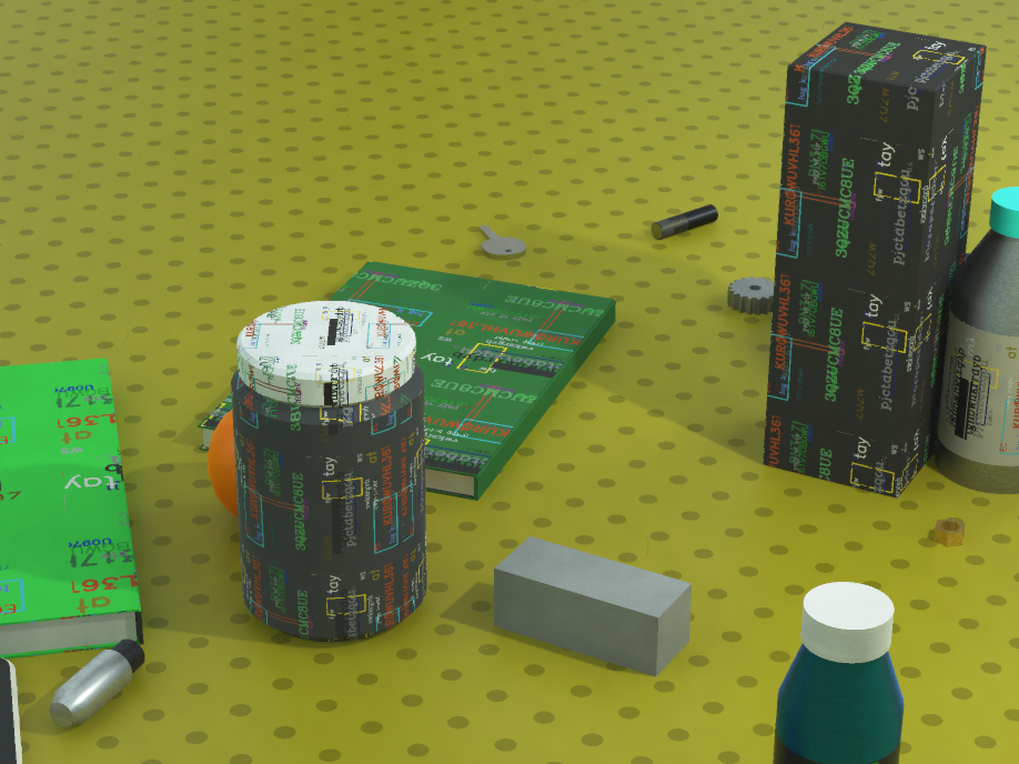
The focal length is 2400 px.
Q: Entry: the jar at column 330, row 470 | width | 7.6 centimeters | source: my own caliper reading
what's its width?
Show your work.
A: True size ≈ 7.6 cm (as stated)
There's nothing to calculate: the width is 7.6 cm.
